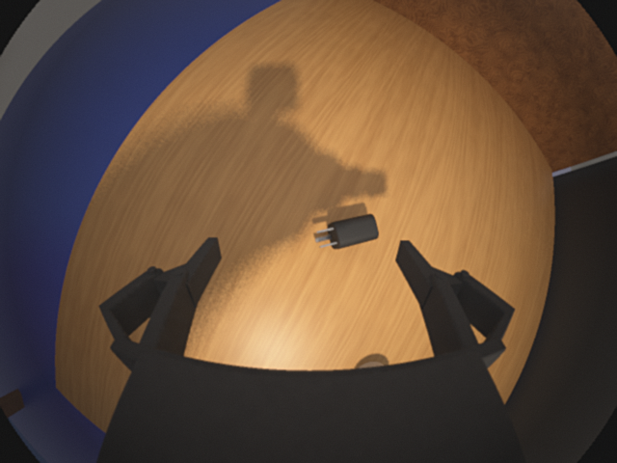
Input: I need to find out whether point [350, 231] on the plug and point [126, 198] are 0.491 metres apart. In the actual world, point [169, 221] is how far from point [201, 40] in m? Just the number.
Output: 1.643
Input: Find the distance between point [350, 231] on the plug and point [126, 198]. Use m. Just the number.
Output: 0.231
